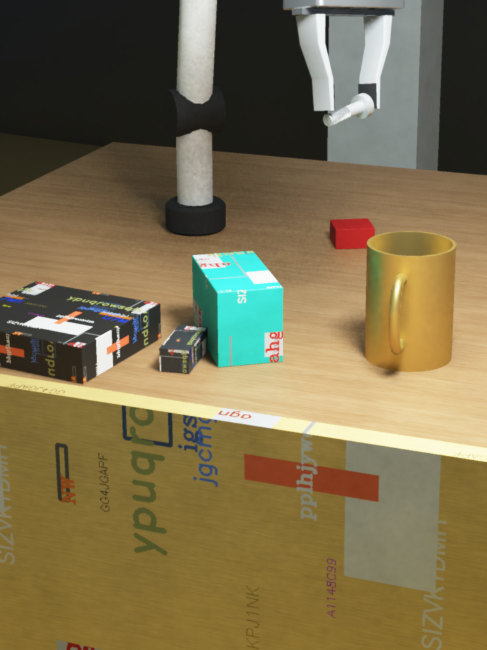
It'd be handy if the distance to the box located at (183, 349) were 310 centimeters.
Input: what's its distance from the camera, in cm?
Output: 145.1 cm
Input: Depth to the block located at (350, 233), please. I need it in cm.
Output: 182 cm
